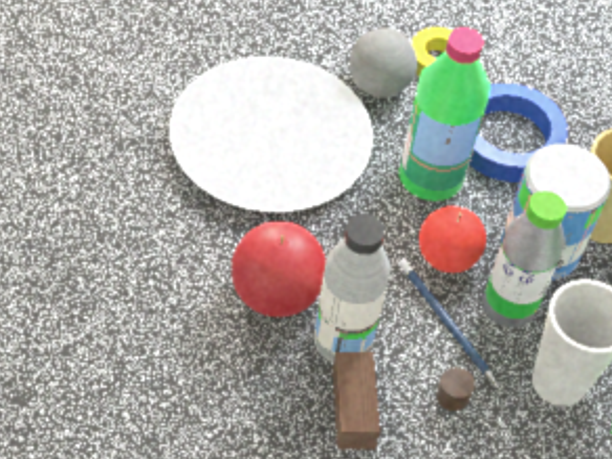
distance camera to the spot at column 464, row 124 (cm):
110.8
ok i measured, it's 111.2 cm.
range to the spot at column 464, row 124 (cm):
111.2
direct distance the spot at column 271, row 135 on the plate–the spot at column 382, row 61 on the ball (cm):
12.8
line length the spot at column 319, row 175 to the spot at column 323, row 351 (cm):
19.6
